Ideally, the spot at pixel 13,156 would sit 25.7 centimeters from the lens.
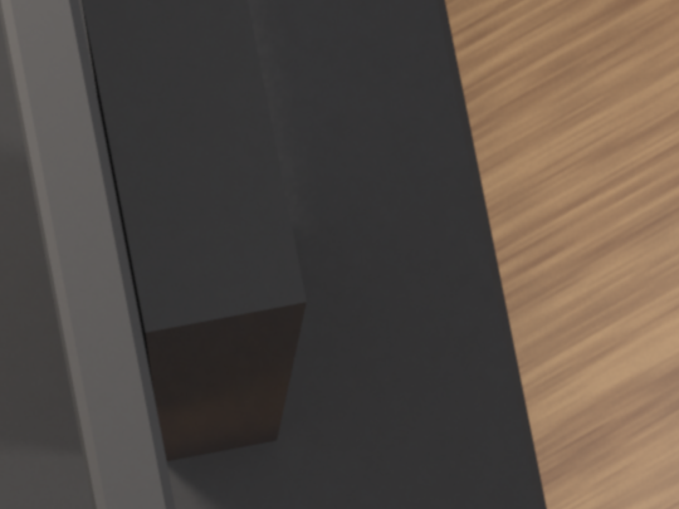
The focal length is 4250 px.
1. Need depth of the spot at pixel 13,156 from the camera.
92.1 centimeters
